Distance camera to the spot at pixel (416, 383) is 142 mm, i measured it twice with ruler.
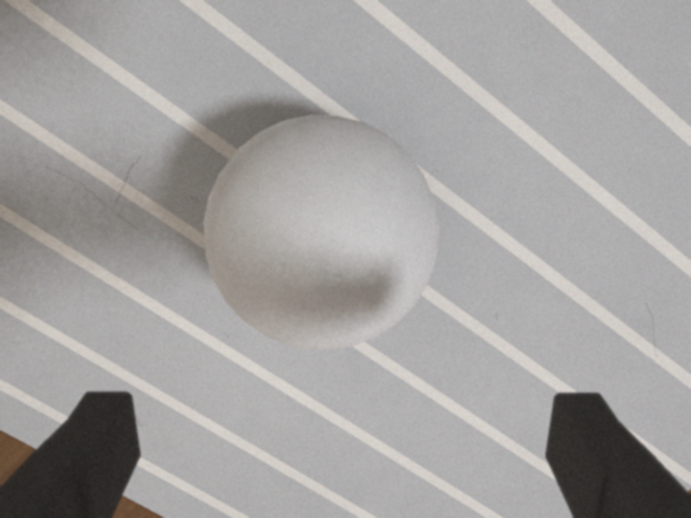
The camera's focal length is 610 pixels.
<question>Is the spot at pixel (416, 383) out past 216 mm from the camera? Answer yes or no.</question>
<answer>No</answer>
